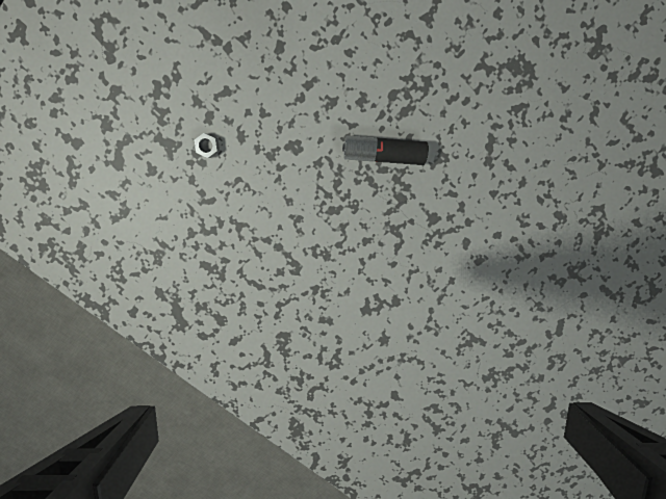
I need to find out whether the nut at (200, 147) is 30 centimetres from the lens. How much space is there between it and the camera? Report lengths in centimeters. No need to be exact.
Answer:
~23 centimetres.
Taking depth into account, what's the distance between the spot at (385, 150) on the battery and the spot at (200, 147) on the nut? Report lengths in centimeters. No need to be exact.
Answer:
~11 centimetres.
